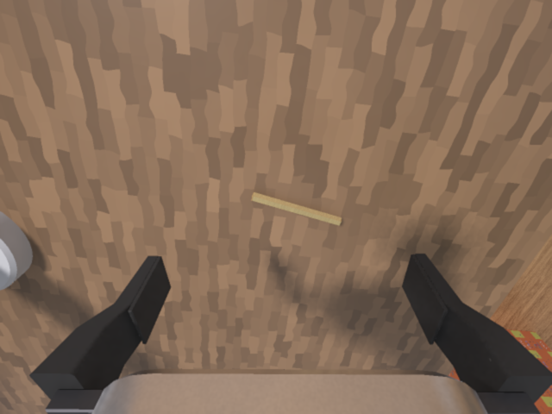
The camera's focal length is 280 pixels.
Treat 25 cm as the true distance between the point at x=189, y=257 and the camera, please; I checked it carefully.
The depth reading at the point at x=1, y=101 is 18.6 cm.
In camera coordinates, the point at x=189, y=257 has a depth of 25 cm.
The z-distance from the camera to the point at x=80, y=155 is 20.4 cm.
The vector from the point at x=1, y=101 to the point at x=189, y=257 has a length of 16.7 cm.
